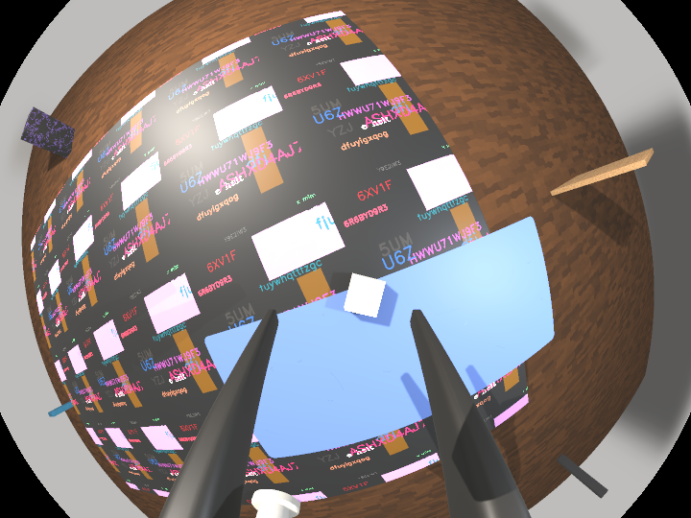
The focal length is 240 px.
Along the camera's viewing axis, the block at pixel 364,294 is 24.8 centimeters out.
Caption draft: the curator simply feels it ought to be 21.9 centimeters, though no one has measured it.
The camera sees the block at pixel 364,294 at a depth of 24.8 centimeters.
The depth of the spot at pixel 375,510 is 113.3 centimeters.
